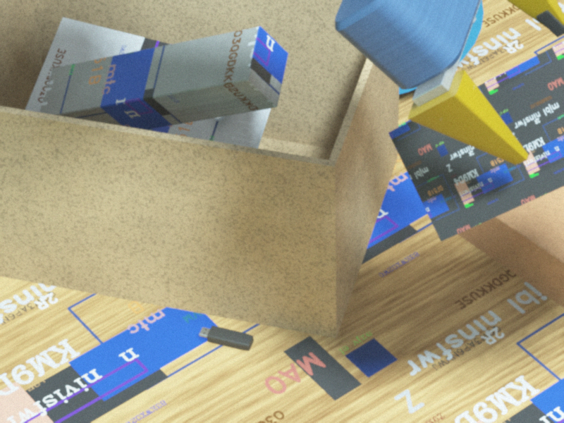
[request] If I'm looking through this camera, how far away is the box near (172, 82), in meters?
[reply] 1.36 m.
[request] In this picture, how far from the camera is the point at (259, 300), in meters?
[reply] 1.424 m.
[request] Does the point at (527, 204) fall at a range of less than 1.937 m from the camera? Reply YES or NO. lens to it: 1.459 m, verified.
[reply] YES.
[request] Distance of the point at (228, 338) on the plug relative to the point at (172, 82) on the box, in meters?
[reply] 0.195 m.
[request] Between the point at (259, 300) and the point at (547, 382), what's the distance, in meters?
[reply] 0.215 m.
